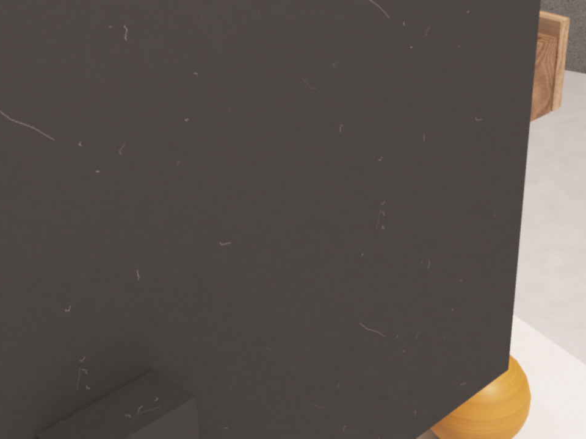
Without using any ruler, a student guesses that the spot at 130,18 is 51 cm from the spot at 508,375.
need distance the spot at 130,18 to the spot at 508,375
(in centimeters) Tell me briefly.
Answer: Around 47.7 cm, point to point.
